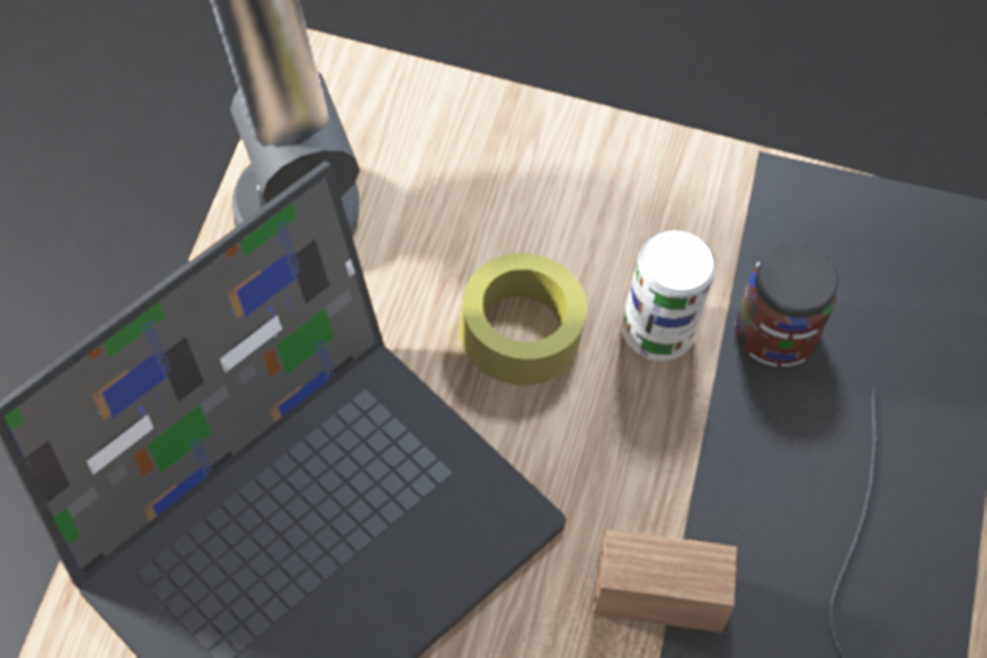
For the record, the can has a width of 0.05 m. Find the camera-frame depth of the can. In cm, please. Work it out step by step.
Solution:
Actual span ≈ 5.0 cm (as stated)
Edges: (632, 284), (704, 307)
Apparent span = √((704 - 632)² + (307 - 284)²) = 76 px
Focal length ≈ 2000 px
Distance = focal length × actual span / apparent span = 2000 × 5.0 / 76 = 131.6 cm
